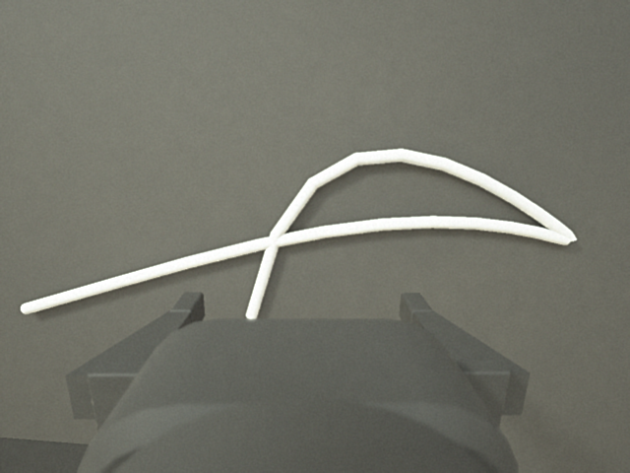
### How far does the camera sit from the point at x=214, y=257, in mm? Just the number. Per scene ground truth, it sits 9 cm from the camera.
90

